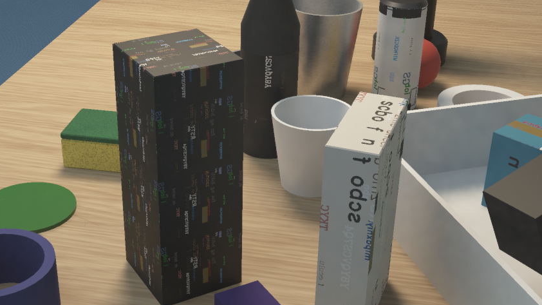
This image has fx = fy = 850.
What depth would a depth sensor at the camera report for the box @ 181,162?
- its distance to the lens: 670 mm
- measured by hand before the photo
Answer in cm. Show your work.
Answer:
Depth ≈ 67.0 cm (your figure)
So the depth is 67.0 cm.
